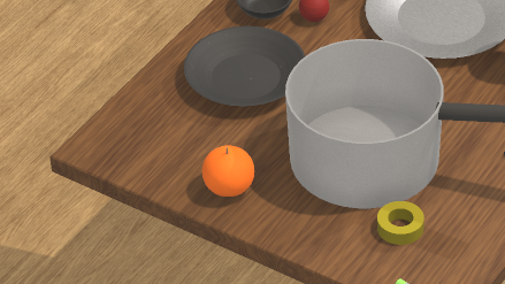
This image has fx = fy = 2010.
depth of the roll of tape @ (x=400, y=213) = 8 feet
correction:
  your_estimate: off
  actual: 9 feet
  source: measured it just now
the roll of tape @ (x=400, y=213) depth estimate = 9 feet
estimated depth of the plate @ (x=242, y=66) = 10 feet
